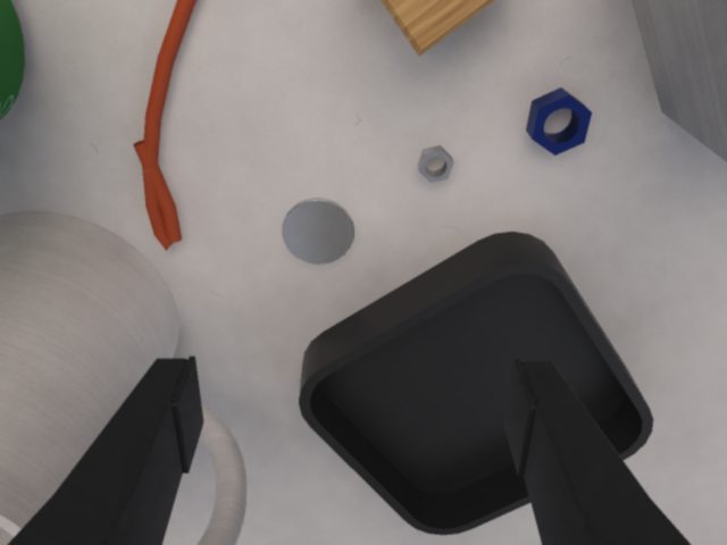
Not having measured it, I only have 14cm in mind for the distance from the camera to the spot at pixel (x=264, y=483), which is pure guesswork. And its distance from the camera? 28.4cm
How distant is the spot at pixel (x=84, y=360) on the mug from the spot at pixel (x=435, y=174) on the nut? 11.5cm
